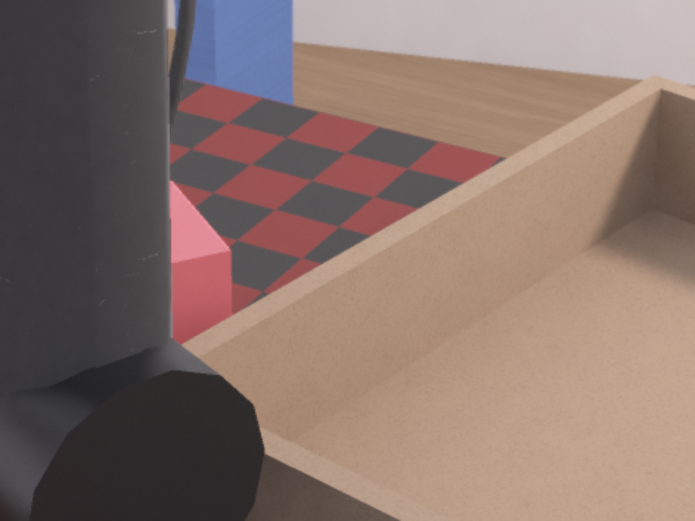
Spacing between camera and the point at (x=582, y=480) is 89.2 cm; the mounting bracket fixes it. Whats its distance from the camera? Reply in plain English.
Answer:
Seen from the camera, the point at (x=582, y=480) lies at a depth of 89.2 cm.
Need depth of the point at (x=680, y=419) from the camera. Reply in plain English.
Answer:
The camera is separated from the point at (x=680, y=419) by 93 cm.
